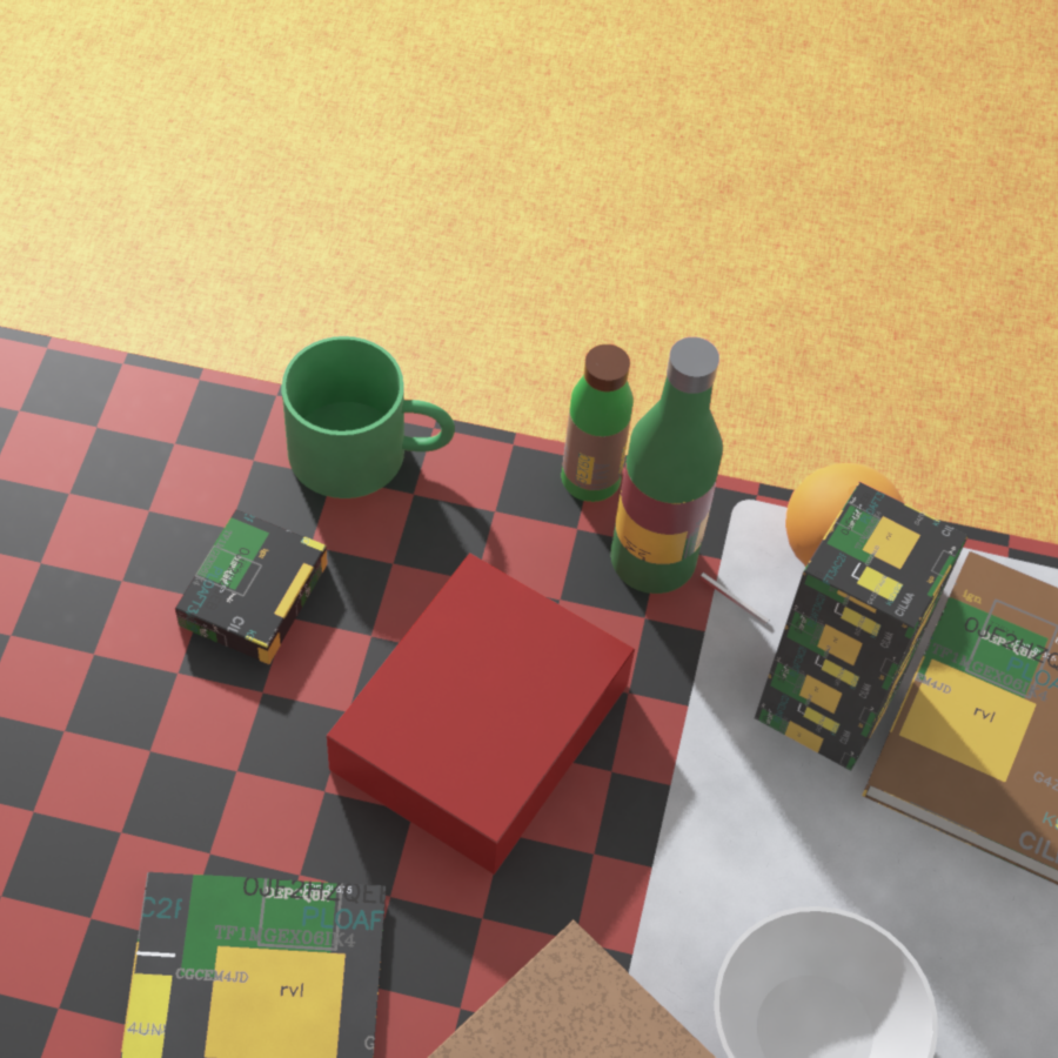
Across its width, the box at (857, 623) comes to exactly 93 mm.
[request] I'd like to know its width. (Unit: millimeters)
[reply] 93 mm.
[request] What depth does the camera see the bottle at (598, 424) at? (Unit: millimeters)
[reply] 1612 mm.
